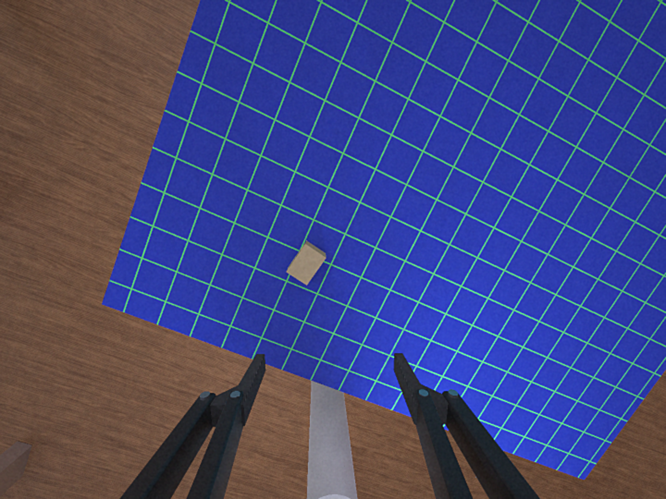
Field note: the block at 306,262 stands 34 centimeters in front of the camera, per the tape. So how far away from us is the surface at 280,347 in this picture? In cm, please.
Approx. 39.2 centimeters
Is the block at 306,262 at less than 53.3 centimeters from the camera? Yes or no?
Yes
